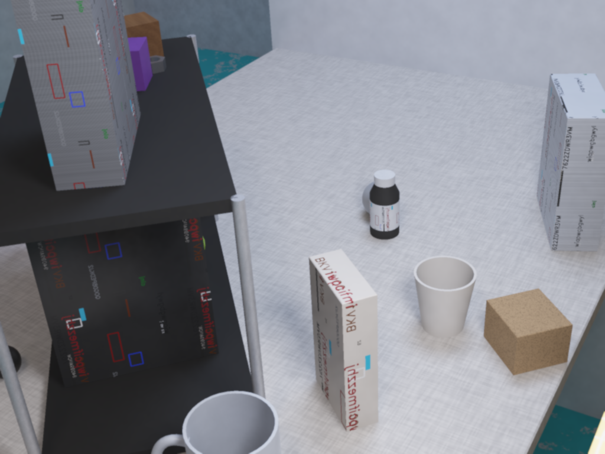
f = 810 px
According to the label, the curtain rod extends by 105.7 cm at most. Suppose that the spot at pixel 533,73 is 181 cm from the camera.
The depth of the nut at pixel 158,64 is 109.3 cm.
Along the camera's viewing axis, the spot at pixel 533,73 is 181 cm out.
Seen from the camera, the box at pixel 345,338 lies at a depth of 88.5 cm.
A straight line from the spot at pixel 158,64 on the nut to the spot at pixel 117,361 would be 39.7 cm long.
